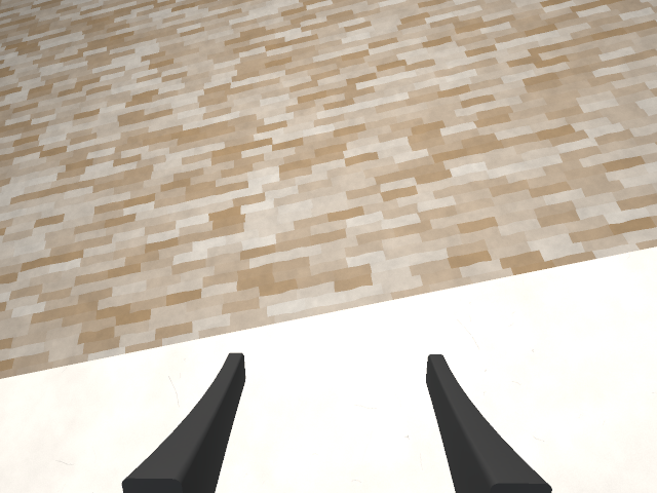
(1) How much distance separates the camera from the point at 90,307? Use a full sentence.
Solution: The camera is separated from the point at 90,307 by 1.25 meters.
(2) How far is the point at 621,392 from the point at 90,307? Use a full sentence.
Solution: The distance from the point at 621,392 to the point at 90,307 is 1.293 meters.
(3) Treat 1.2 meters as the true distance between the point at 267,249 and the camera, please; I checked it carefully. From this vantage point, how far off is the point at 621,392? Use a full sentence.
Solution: The distance from the camera to the point at 621,392 is 0.308 meters.
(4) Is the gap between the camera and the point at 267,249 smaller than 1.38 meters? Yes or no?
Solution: yes
